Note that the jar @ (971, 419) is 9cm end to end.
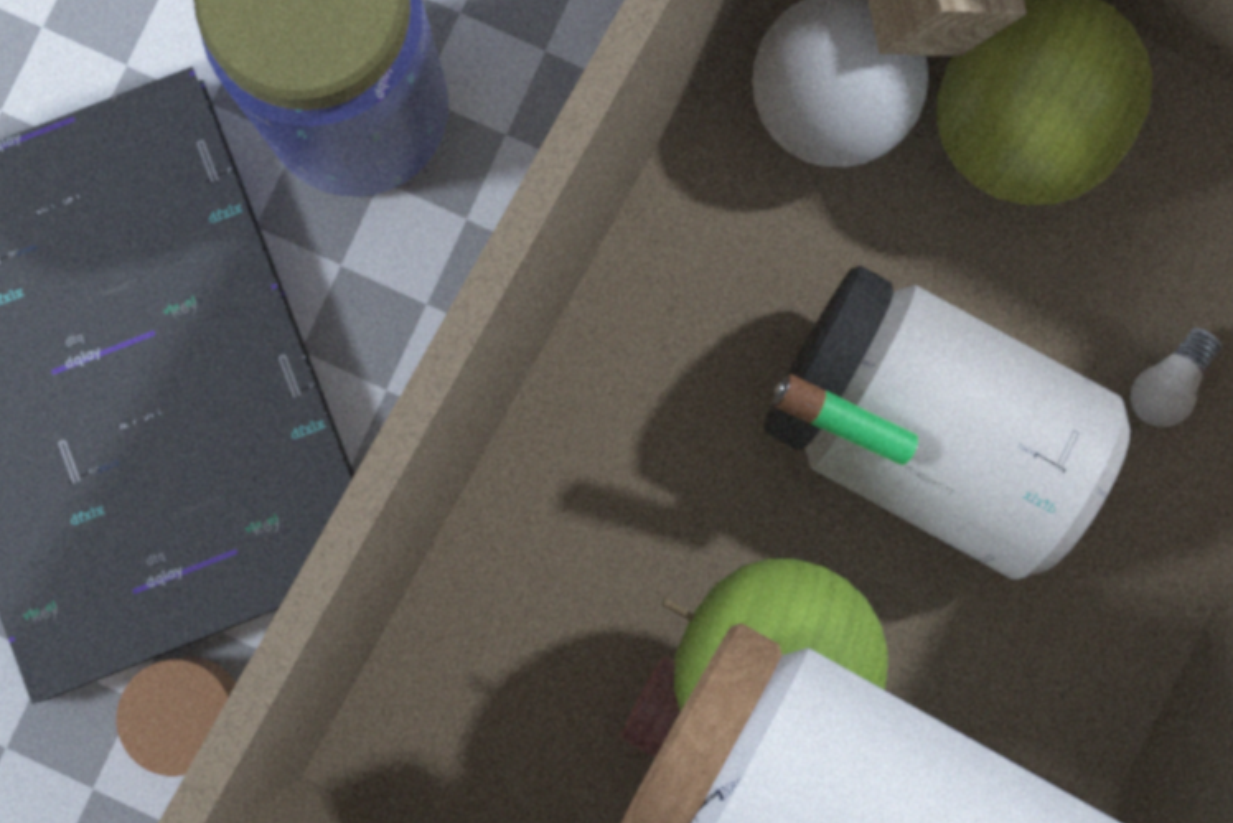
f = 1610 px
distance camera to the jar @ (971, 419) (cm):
43
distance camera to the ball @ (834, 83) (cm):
45
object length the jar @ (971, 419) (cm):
9
